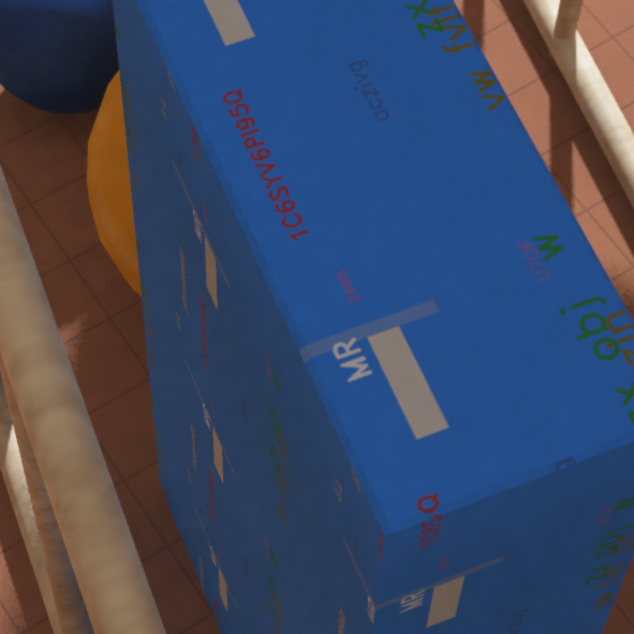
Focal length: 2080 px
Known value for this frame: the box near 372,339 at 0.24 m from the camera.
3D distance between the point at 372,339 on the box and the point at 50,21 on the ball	0.213 m.
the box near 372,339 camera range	0.24 m.
